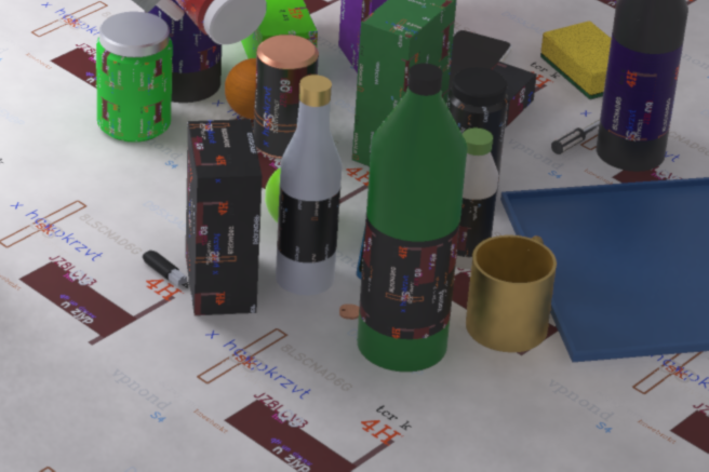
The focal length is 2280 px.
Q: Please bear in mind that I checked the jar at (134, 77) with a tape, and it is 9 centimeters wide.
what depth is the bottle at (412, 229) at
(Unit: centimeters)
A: 234 cm
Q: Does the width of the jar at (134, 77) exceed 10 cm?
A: No
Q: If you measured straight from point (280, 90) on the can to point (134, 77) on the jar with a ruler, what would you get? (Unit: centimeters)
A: 18 cm
